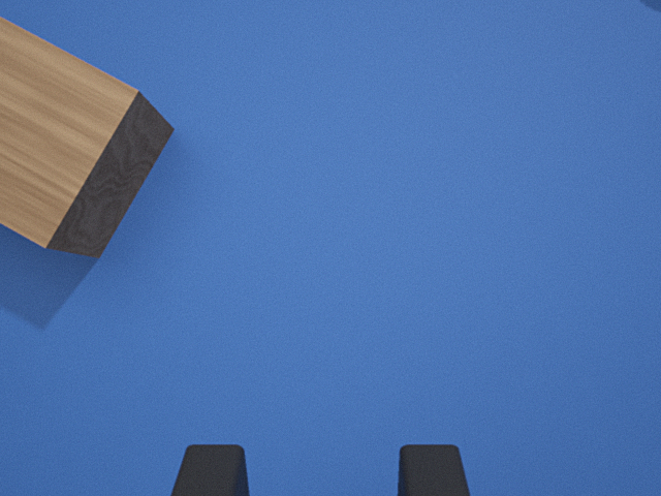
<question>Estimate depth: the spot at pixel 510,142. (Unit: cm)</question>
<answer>It's roughly 15.9 centimetres from the lens.</answer>
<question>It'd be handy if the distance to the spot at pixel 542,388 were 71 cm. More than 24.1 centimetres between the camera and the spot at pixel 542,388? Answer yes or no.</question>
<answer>No.</answer>
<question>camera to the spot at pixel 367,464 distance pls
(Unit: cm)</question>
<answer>15.1 centimetres or so.</answer>
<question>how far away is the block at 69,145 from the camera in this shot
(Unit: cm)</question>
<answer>Somewhere near 13 centimetres.</answer>
